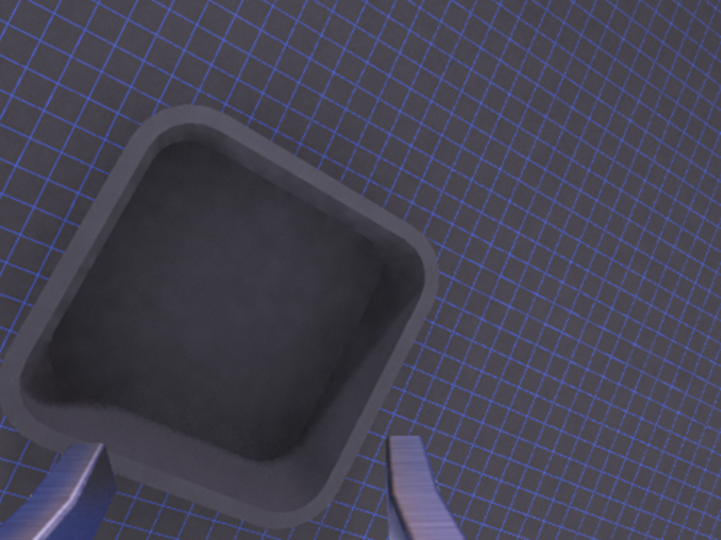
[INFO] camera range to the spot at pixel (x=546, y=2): 0.22 meters
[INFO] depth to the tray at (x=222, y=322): 0.19 meters
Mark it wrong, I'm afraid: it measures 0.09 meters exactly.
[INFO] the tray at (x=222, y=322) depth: 0.09 meters
